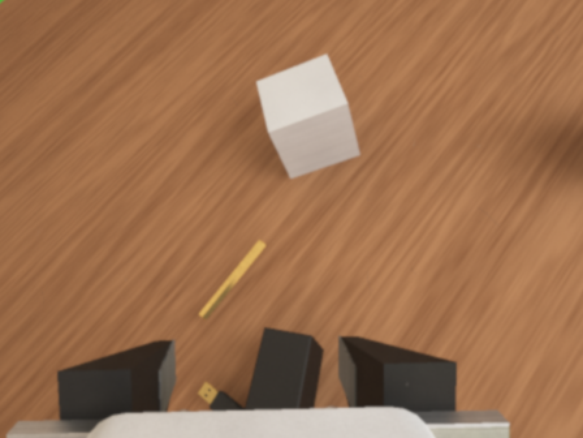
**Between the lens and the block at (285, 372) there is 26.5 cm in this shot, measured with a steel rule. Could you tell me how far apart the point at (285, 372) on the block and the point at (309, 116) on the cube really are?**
approximately 18.4 cm

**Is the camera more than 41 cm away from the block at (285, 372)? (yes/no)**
no

